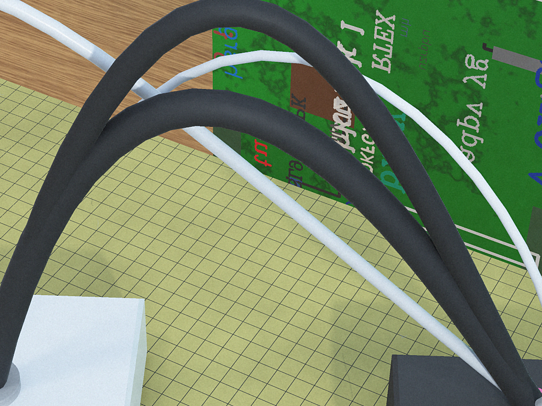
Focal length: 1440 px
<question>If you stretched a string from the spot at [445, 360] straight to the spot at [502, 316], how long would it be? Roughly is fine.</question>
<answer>8cm</answer>
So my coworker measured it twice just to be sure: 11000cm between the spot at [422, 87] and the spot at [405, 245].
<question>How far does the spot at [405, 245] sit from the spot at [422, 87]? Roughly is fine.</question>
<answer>About 52cm, going by the photo. Is 11000cm a typo?</answer>
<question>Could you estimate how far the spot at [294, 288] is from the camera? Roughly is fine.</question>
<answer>67cm</answer>
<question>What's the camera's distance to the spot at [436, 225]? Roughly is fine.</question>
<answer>49cm</answer>
